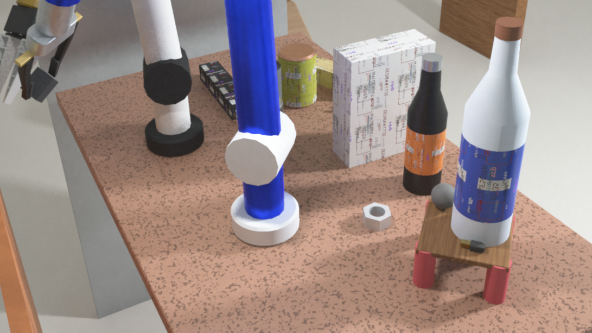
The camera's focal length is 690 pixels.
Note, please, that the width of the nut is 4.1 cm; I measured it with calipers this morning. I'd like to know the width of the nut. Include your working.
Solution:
Real span = 4.1 cm, as given
No estimate is needed, so the answer is 4.1 cm.
